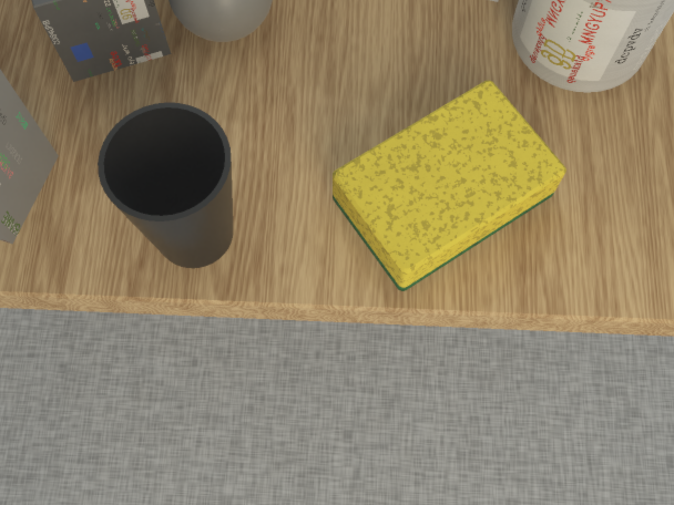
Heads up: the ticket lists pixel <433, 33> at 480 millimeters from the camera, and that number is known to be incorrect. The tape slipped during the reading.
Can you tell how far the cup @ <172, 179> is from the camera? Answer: Roughly 482 millimeters.
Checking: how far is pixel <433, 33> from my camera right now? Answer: Roughly 552 millimeters.
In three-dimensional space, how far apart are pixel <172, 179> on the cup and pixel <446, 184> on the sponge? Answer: Roughly 157 millimeters.
